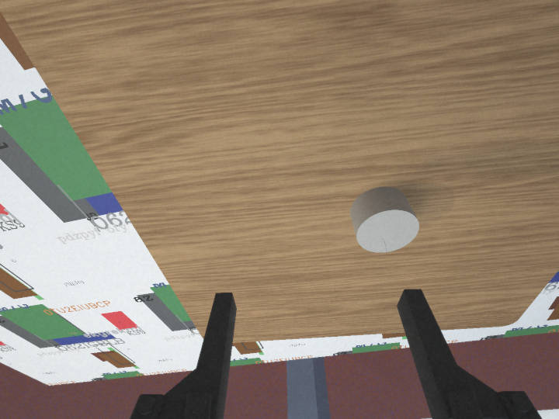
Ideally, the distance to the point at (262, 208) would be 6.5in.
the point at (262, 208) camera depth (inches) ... 7.6
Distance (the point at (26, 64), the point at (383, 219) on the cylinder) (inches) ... 7.6
